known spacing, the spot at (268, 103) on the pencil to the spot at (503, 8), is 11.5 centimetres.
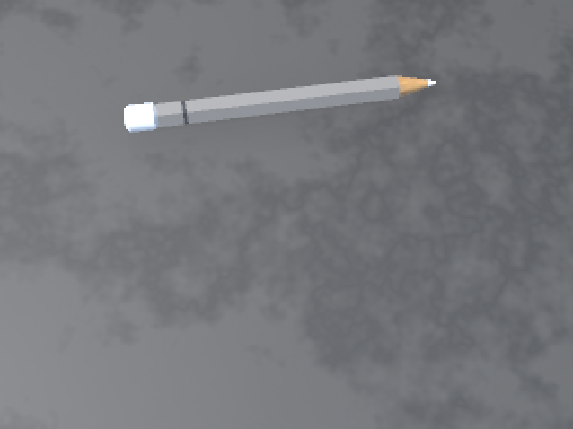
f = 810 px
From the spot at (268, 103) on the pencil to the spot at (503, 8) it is 11.5 centimetres.
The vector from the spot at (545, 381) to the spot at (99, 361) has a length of 15.7 centimetres.
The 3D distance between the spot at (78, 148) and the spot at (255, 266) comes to 8.2 centimetres.
